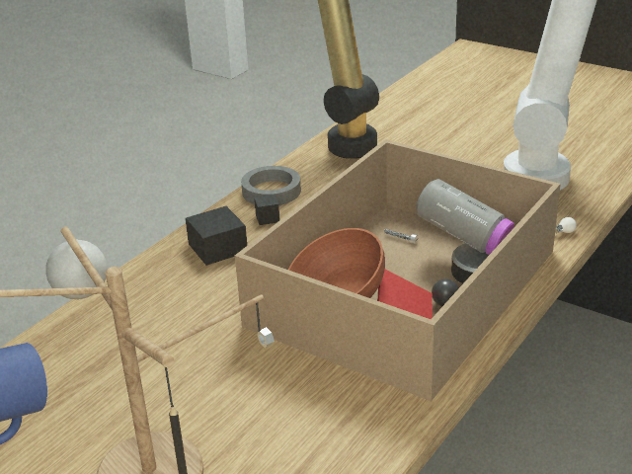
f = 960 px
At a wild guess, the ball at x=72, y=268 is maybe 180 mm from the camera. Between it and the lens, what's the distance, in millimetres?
Roughly 1032 mm.
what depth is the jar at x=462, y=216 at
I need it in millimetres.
Roughly 1382 mm.
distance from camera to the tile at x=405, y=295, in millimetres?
Roughly 1312 mm.
